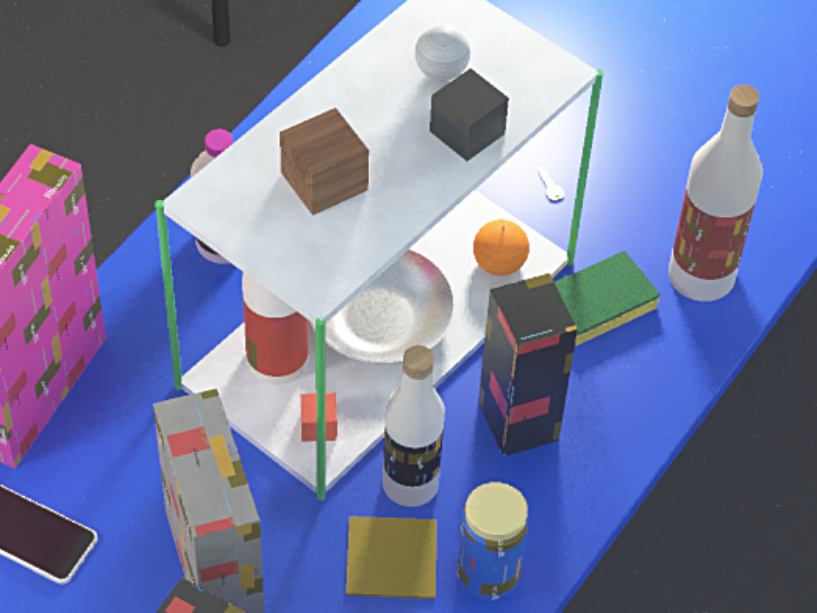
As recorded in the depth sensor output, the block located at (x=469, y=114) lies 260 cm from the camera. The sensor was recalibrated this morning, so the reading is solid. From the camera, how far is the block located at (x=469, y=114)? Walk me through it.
Depth = 260.0 cm (from the question)
Answer: 260.0 cm
